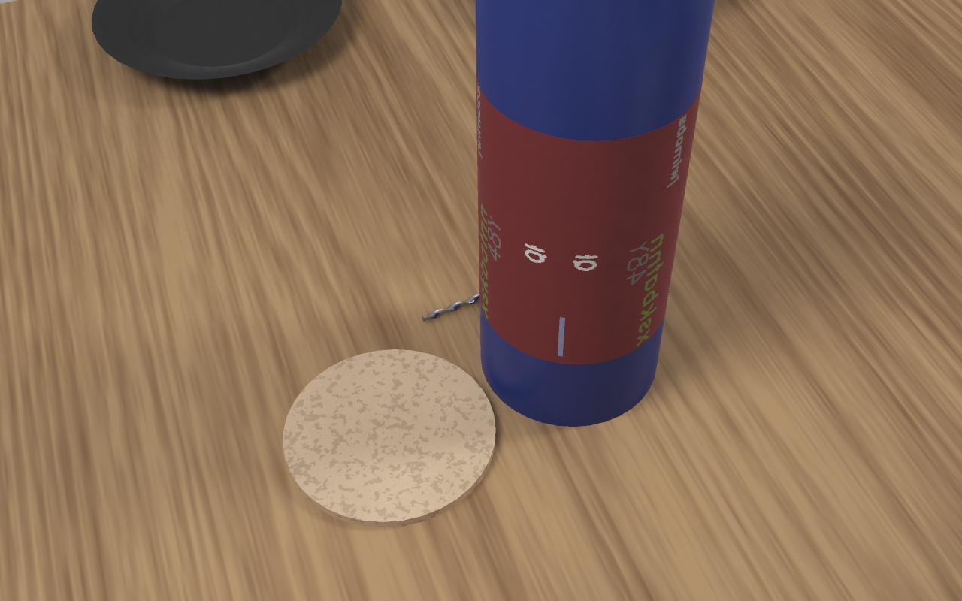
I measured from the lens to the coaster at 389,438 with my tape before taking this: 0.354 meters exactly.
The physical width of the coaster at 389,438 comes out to 0.065 meters.
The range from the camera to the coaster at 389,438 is 0.354 meters.
